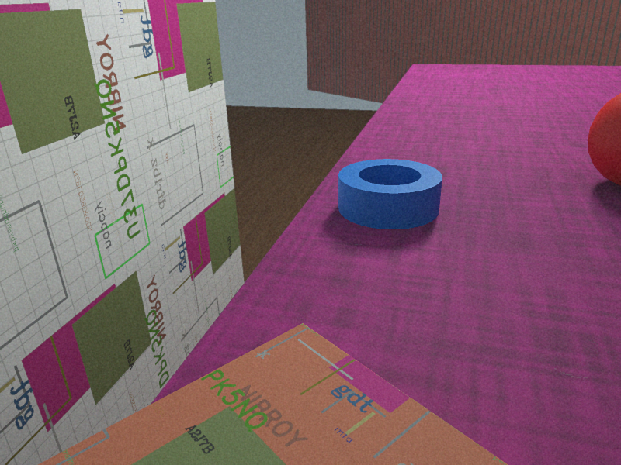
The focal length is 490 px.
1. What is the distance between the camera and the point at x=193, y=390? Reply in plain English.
The camera sees the point at x=193, y=390 at a depth of 4.1 in.
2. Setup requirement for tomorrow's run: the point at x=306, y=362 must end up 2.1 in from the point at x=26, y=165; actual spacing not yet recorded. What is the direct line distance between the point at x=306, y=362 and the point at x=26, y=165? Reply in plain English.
From the point at x=306, y=362 to the point at x=26, y=165 it is 19.2 in.
